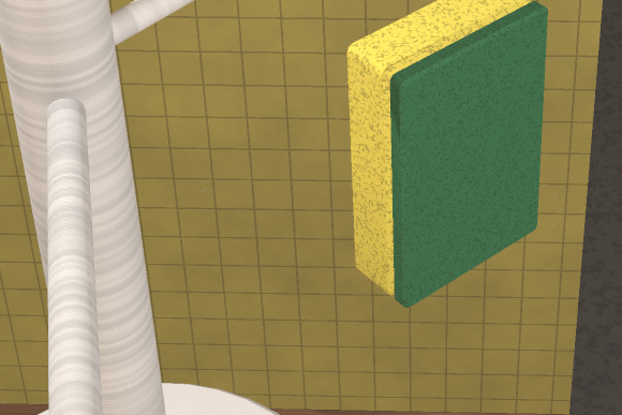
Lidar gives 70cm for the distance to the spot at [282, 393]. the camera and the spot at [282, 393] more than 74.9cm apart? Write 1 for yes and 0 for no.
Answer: 0
